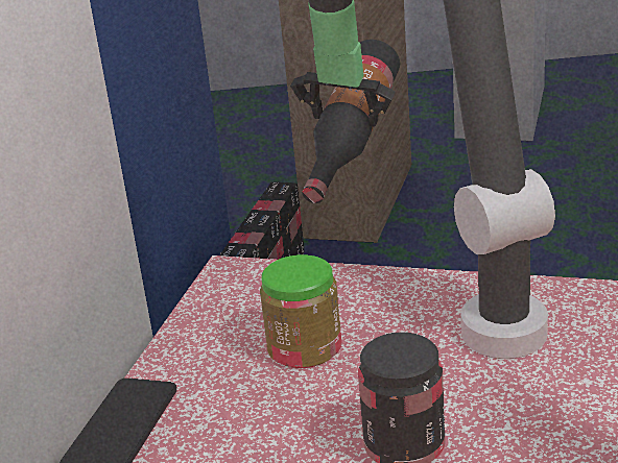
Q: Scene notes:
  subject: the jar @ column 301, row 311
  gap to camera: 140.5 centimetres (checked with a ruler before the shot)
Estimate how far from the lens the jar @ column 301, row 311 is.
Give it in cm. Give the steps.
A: Distance from the camera = 140.5 cm (your figure)
Answer: 140.5 cm
